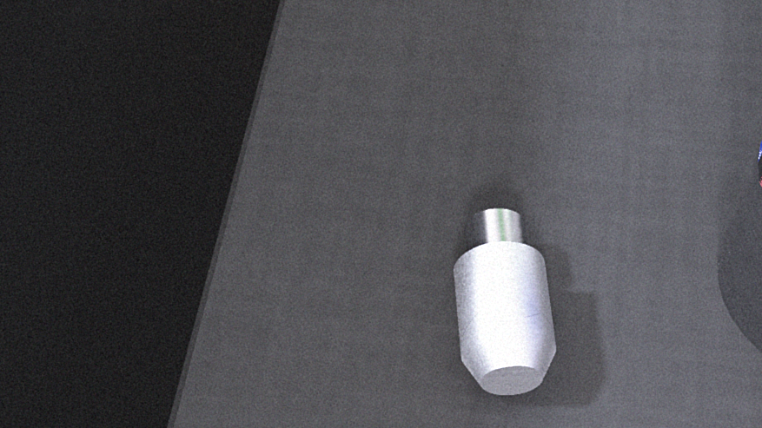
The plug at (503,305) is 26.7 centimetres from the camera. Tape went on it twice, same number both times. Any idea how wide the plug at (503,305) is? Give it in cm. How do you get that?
Distance = 26.7 cm, as given
Endpoints: (457, 304), (548, 296)
Size in pixels = sqrt((548 - 457)**2 + (304 - 296)**2) = 91 px
Focal length ~ 1210 px
Real size = distance * size in pixels / focal length = 26.7 * 91 / 1210 = 2.0 cm
